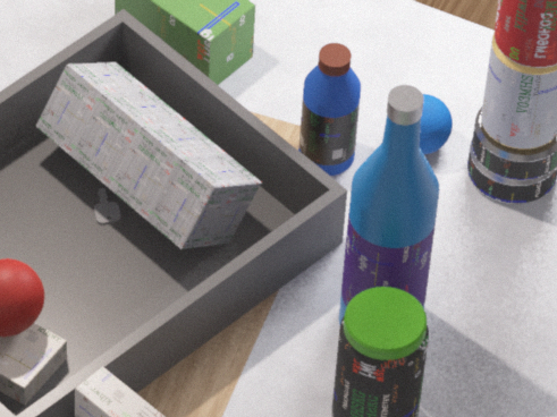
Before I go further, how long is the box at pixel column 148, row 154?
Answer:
The span of the box at pixel column 148, row 154 along its longest direction is 0.21 metres.
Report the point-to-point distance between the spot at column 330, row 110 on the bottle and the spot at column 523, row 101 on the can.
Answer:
The direct distance between the spot at column 330, row 110 on the bottle and the spot at column 523, row 101 on the can works out to 0.18 metres.
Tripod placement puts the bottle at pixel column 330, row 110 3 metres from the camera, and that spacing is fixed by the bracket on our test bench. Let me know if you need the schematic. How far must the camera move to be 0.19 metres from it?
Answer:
That would be 2.81 metres.
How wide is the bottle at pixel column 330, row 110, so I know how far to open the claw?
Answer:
The span of the bottle at pixel column 330, row 110 from edge to edge is 0.05 metres.
